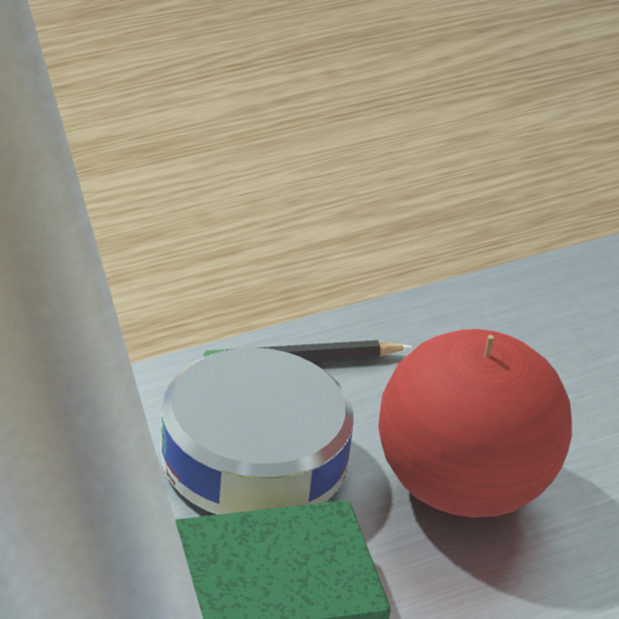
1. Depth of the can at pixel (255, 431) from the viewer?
78.6 cm
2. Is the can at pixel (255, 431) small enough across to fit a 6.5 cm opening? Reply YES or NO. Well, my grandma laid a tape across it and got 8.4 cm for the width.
NO
